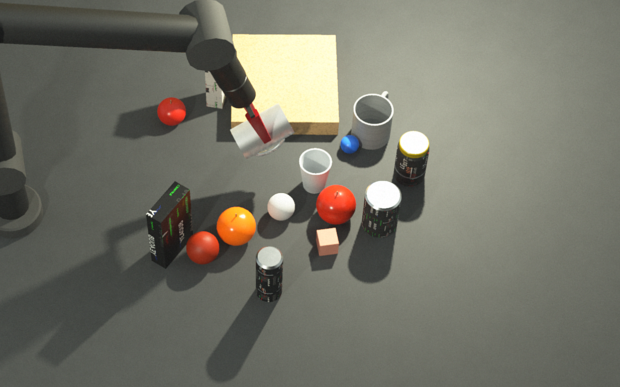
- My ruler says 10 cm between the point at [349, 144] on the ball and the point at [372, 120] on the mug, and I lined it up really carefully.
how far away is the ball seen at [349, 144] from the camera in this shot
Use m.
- 2.64 m
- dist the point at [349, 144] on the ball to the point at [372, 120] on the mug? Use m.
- 0.1 m
